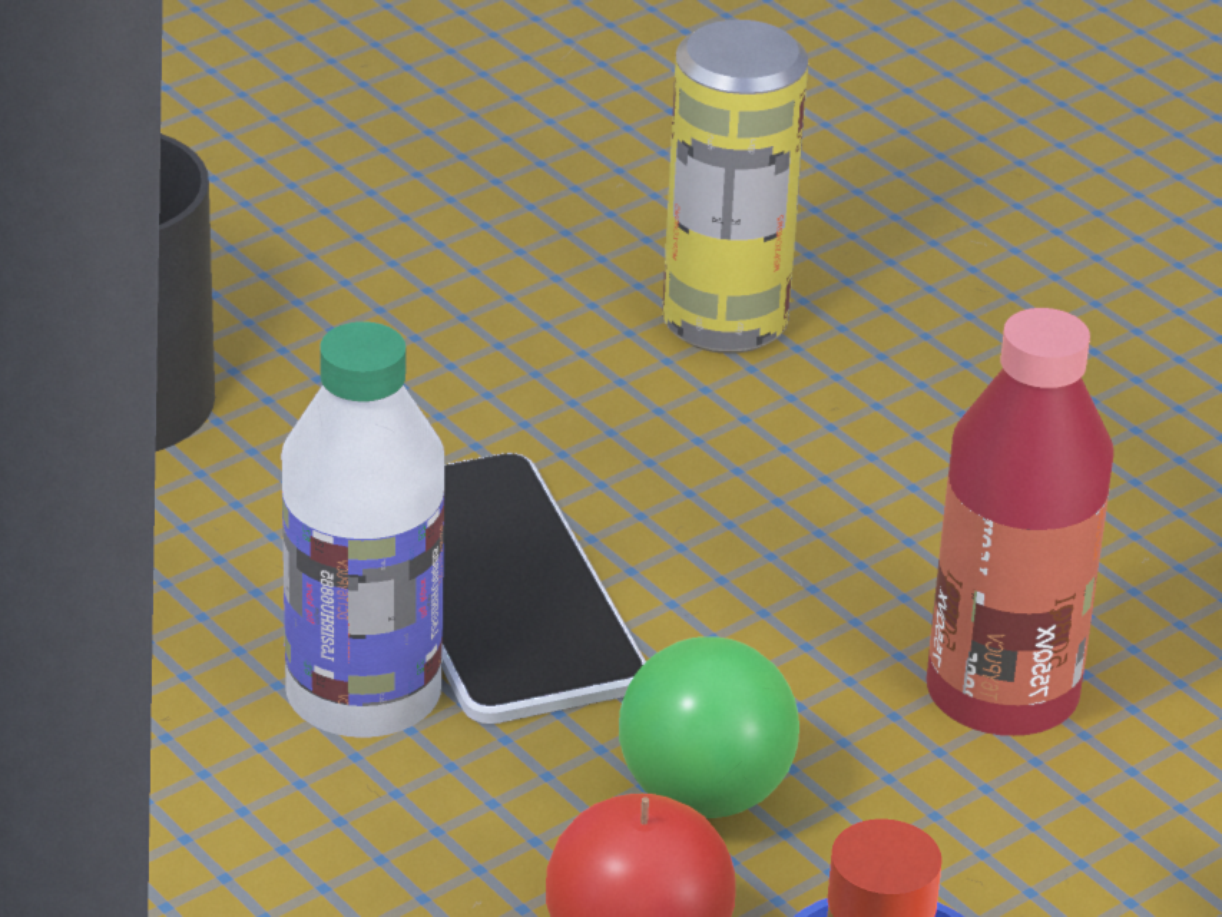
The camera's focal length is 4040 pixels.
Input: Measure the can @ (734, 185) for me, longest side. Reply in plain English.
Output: The true length of the can @ (734, 185), not its pixel size, is 0.14 metres.
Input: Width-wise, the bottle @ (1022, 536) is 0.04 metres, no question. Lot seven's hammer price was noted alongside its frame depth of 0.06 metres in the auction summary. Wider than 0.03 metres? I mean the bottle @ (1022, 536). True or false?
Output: True.
